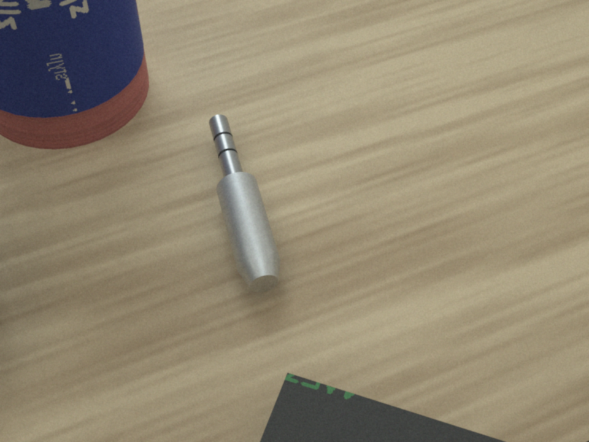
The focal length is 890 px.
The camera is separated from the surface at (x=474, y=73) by 32 cm.
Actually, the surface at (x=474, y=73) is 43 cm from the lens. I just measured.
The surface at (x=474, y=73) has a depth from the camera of 43 cm.
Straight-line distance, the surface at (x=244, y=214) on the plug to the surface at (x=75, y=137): 9.4 cm.
